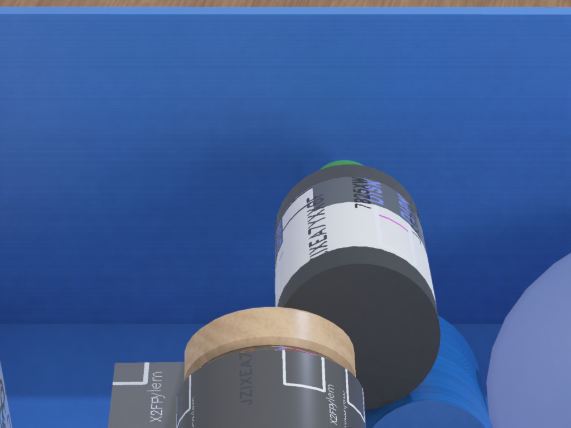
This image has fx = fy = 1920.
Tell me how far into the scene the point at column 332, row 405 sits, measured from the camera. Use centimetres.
62.3
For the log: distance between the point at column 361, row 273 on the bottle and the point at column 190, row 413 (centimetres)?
9.4
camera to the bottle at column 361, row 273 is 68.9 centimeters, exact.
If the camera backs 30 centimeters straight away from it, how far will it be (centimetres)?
98.9
